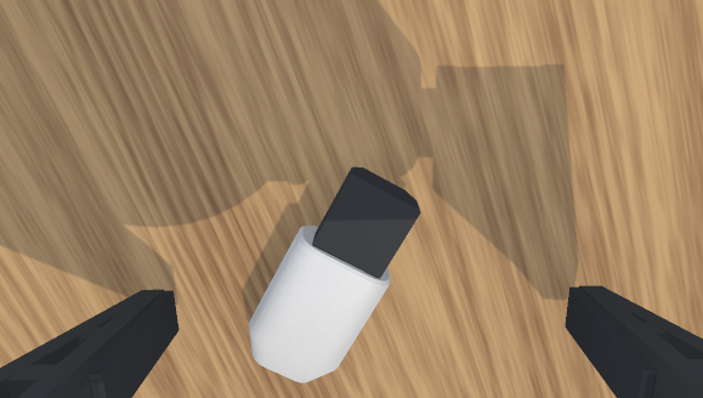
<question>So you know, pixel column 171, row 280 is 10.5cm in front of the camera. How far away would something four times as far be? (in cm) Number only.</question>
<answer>42</answer>
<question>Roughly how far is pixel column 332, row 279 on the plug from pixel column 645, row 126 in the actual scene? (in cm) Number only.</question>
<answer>6.7</answer>
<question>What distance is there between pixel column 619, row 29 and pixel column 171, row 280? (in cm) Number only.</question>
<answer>10</answer>
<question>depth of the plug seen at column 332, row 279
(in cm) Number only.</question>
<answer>9</answer>
